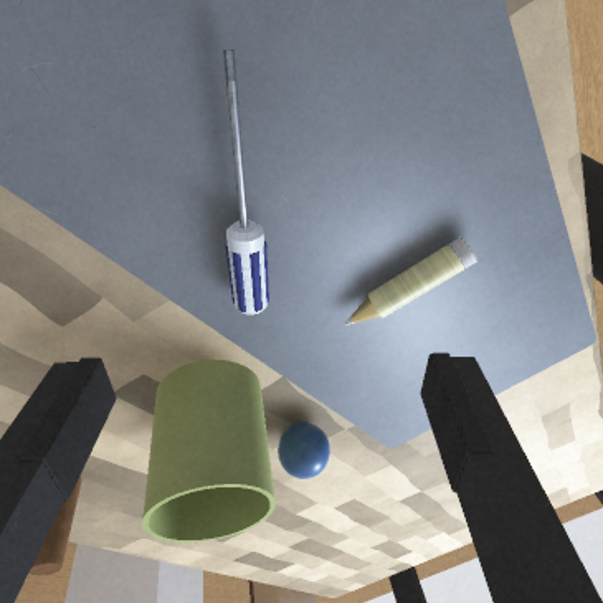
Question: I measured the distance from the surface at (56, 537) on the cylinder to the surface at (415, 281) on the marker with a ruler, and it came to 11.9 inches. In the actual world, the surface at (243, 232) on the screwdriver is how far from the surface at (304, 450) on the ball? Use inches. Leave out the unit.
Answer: 7.5

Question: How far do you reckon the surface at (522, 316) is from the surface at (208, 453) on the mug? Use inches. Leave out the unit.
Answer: 9.4

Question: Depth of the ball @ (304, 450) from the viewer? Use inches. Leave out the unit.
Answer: 12.1

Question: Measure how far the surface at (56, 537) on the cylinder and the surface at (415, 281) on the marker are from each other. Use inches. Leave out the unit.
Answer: 11.9

